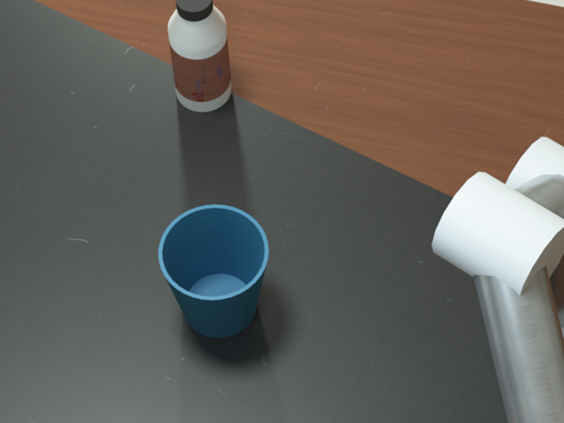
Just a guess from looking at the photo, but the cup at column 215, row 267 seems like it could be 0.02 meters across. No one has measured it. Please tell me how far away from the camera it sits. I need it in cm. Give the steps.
Real span ≈ 8.4 cm
Opposite edges: (172, 291), (267, 244)
Apparent span = √((267 - 172)² + (291 - 244)²) = 106 px
Focal length ≈ 1920 px
Depth = focal length · real span / apparent span = 1920 · 8.4 / 106 = 152.2 cm
